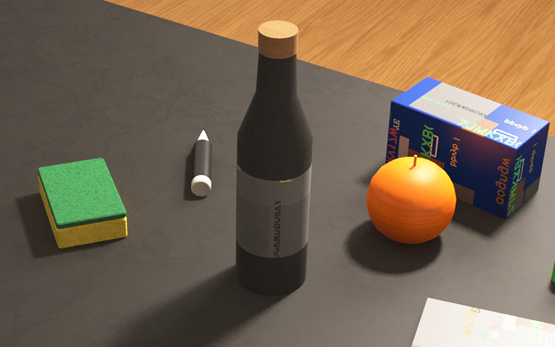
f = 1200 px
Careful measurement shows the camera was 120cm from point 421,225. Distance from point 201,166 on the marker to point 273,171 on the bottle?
24.4cm
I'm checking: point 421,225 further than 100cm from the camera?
Yes
